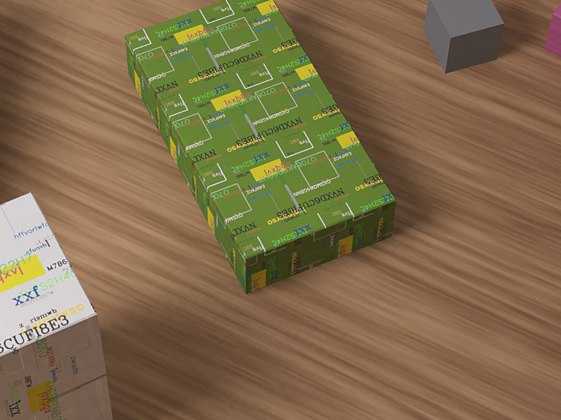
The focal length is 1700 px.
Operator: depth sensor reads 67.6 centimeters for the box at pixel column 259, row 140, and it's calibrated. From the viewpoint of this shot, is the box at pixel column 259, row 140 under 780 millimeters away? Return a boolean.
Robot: true
